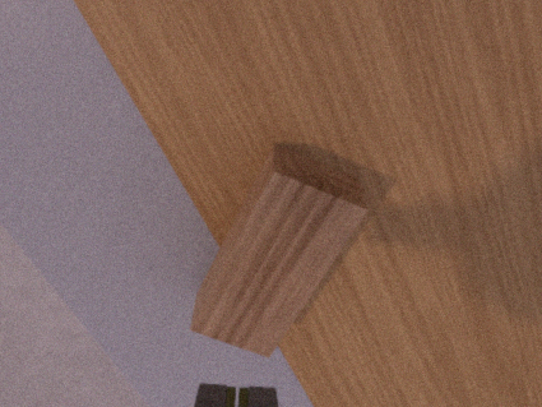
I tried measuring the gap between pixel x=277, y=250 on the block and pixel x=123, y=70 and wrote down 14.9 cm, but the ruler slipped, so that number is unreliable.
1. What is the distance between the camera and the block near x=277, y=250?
The depth of the block near x=277, y=250 is 17.6 cm.
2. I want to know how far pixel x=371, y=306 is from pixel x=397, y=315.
From pixel x=371, y=306 to pixel x=397, y=315 it is 1.1 cm.
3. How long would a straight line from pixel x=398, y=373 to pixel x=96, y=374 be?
A straight line from pixel x=398, y=373 to pixel x=96, y=374 would be 134.8 cm long.
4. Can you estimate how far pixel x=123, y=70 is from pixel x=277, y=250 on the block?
Measured point to point, pixel x=277, y=250 on the block and pixel x=123, y=70 are 7.5 cm apart.
